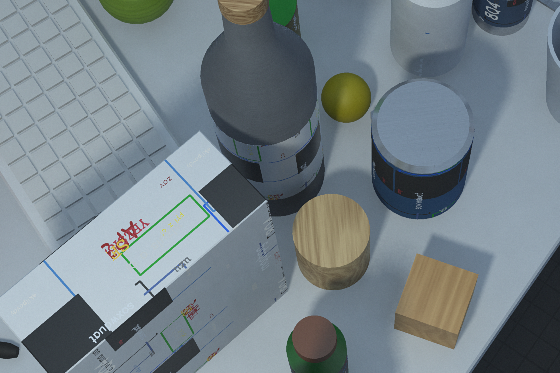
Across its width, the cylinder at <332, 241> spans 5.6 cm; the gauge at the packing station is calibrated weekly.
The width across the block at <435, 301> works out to 4.9 cm.
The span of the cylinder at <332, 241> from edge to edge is 5.6 cm.
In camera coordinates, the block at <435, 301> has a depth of 96.9 cm.
